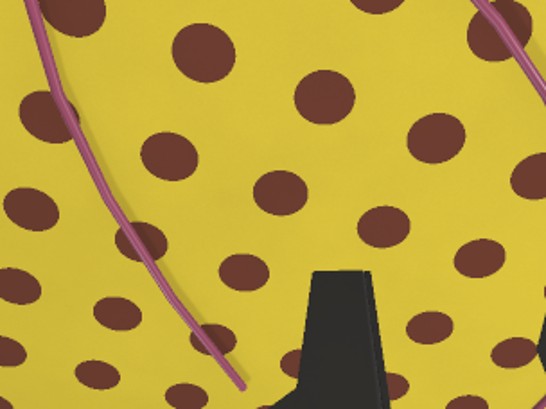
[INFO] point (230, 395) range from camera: 25.8 cm
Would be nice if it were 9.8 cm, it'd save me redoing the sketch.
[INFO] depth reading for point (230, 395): 25.8 cm
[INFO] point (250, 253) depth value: 21.7 cm
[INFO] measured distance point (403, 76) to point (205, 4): 5.3 cm
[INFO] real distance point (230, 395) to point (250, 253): 7 cm
